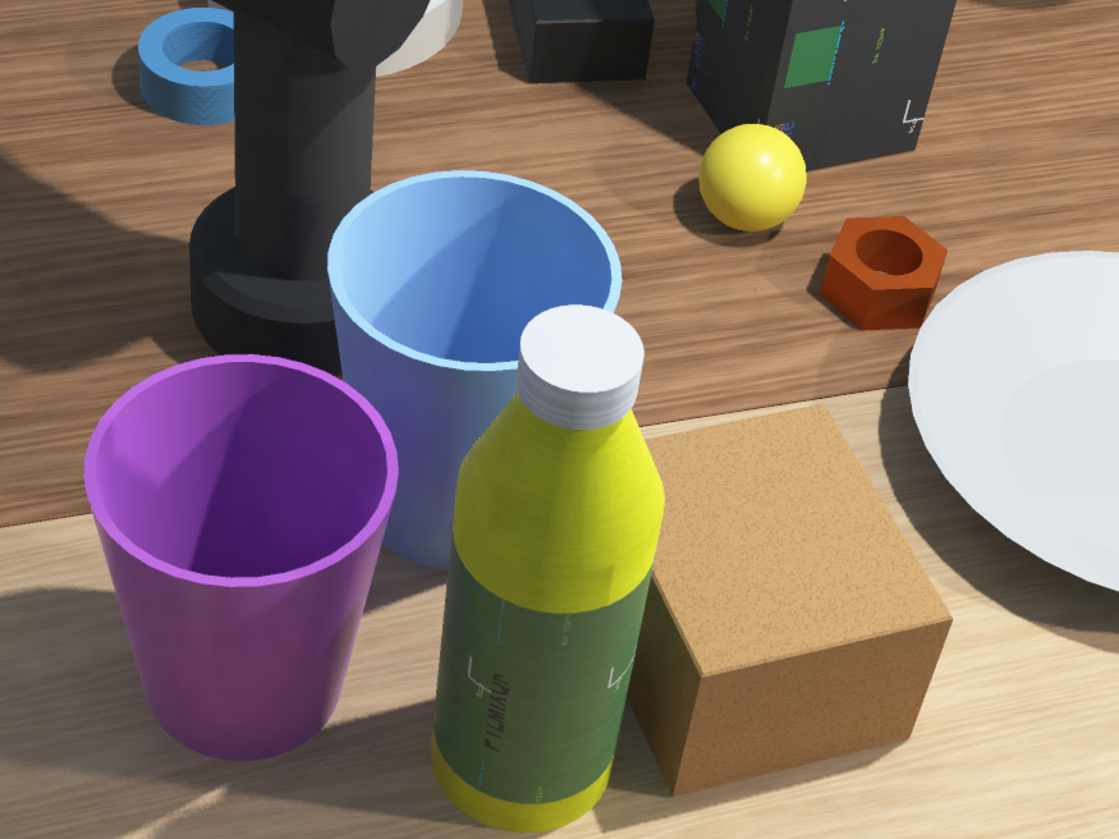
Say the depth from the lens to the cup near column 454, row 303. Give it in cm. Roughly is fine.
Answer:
70 centimetres.
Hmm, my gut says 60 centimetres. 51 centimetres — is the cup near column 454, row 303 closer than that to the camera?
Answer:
Nope.
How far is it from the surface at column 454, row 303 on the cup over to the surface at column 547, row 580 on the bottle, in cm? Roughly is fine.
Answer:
17 centimetres.
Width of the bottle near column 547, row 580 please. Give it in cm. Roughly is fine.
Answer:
5 centimetres.
